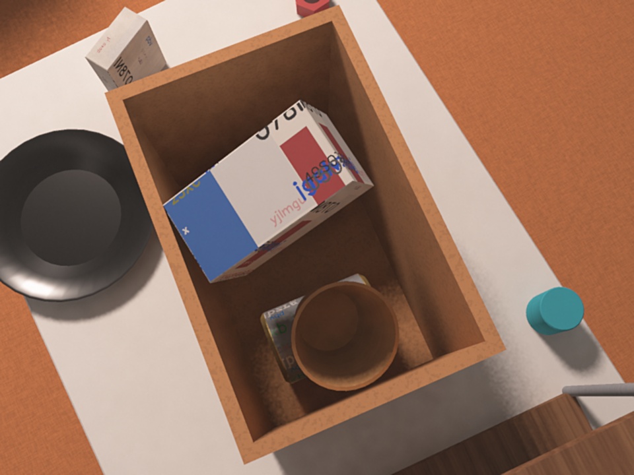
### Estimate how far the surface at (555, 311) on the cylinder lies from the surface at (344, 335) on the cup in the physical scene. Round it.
I get 0.21 m.

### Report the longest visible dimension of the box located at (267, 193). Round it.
About 0.14 m, I think.

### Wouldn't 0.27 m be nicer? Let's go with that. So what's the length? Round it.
My estimate is 0.14 m.

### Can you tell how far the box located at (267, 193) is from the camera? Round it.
About 0.47 m from the camera.

